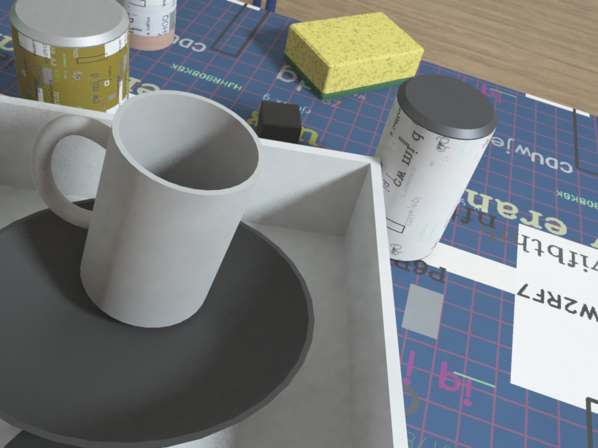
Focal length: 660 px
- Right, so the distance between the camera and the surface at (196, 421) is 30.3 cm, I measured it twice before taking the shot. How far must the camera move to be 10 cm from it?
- 20.3 cm.
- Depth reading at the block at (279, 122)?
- 51.8 cm.
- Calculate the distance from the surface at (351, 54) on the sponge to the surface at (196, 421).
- 39.4 cm.
